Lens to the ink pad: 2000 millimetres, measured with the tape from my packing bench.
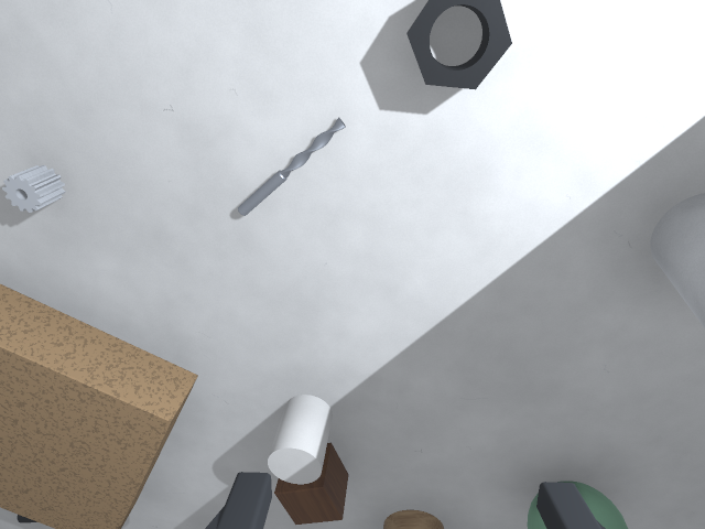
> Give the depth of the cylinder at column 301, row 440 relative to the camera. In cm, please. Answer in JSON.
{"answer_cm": 29.2}
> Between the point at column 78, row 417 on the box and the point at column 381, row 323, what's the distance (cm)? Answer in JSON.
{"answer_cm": 21.7}
